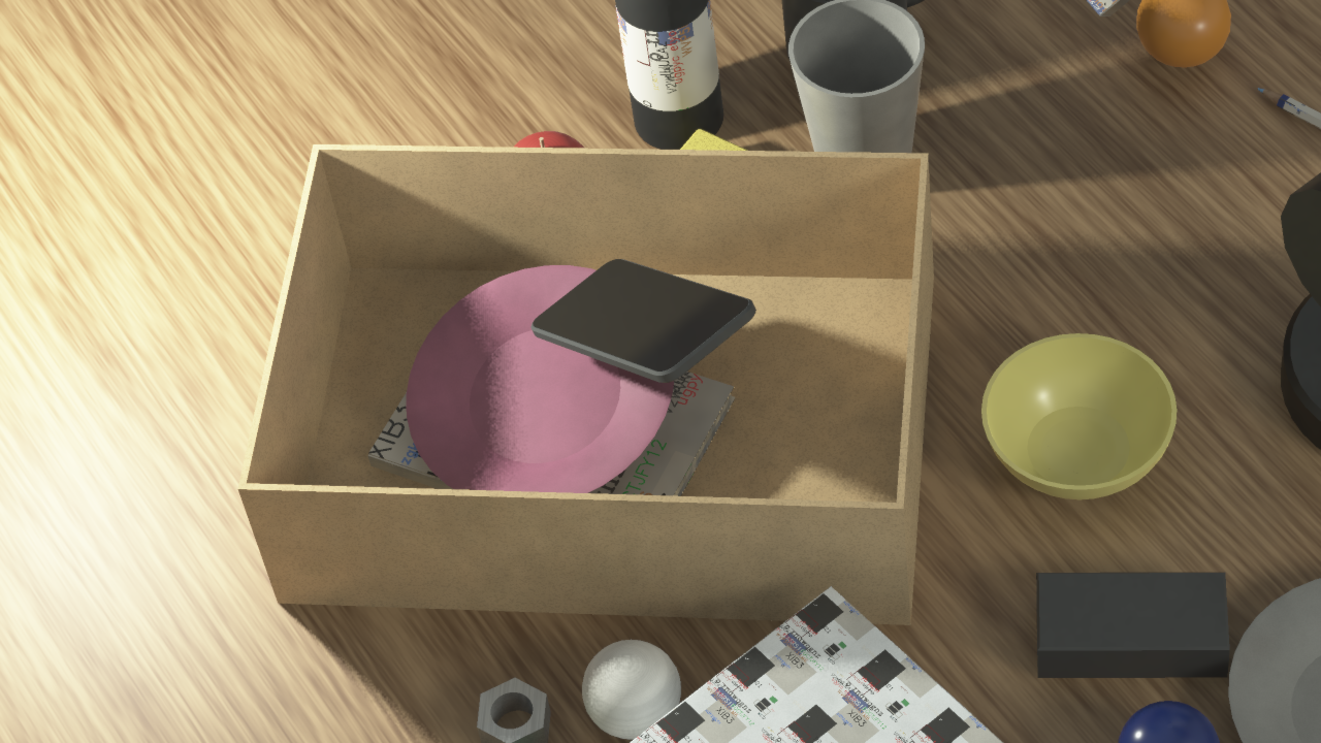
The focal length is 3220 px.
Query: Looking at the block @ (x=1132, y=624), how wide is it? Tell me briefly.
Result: About 0.06m.
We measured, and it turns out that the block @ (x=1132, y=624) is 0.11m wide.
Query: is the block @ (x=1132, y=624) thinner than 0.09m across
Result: No
